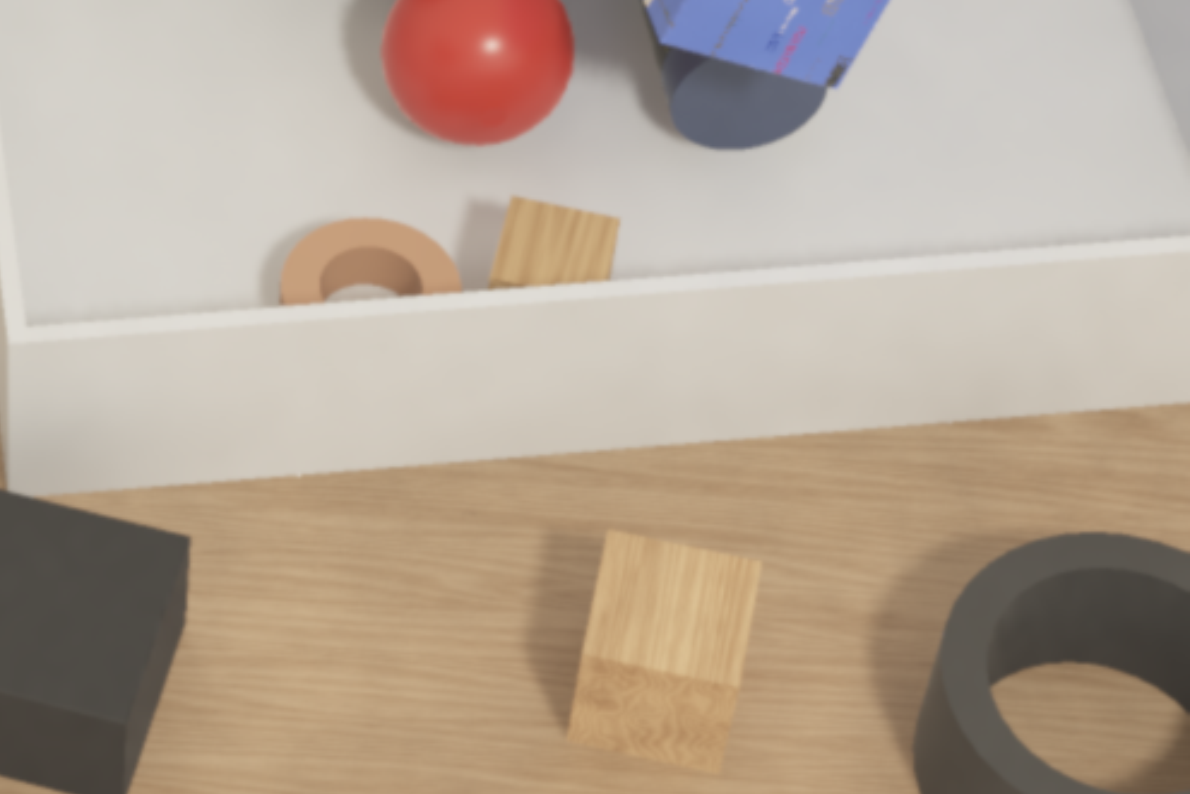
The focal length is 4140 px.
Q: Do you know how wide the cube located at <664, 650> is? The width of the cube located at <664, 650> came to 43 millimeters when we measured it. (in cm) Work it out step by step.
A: Physical size: about 4.3 cm (given)
There's nothing to calculate: the width is 4.3 cm.
